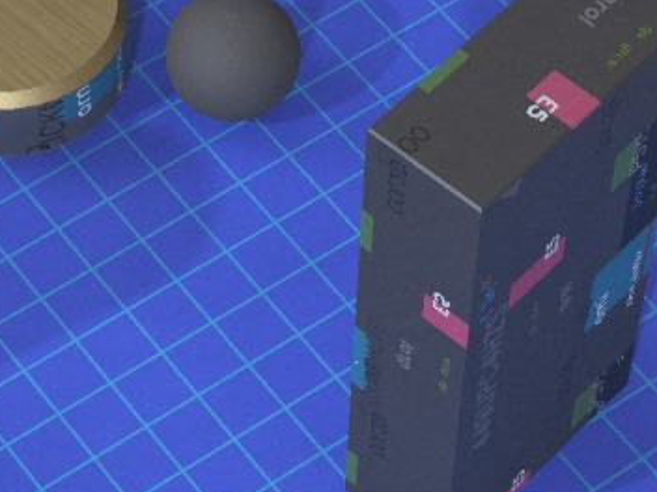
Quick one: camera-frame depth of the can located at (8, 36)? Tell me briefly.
Its depth is about 42.6 in.
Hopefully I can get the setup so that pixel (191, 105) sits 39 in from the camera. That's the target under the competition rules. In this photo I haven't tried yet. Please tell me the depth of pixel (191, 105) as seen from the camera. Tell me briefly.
Pixel (191, 105) sits about 42.9 in away.
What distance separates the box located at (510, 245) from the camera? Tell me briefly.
It's roughly 34.9 in from the lens.
